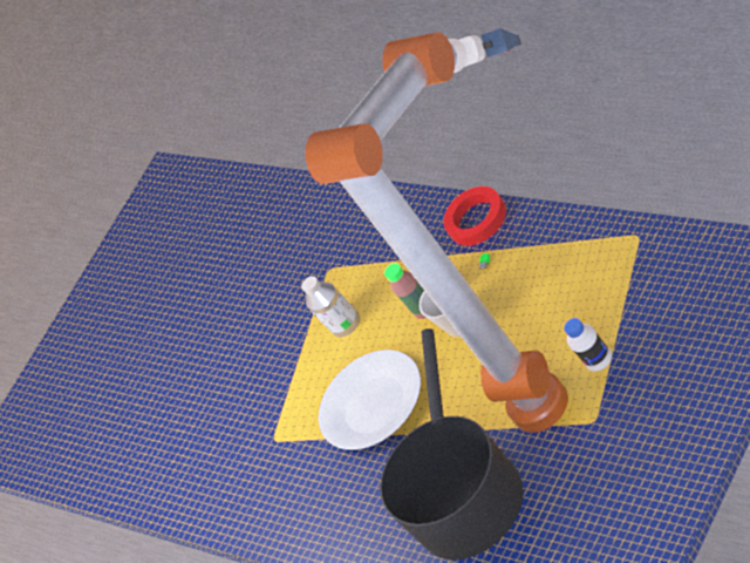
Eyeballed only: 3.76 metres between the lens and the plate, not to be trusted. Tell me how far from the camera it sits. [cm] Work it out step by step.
Actual size ≈ 19.4 cm
Edge pixels: (328, 440), (409, 359)
Size in the image = sqrt((409 - 328)^2 + (440 - 359)^2) = 115 px
Focal length ≈ 2210 px
Distance from the camera = focal length * actual size / size in the image = 2210 * 19.4 / 115 = 372.8 cm
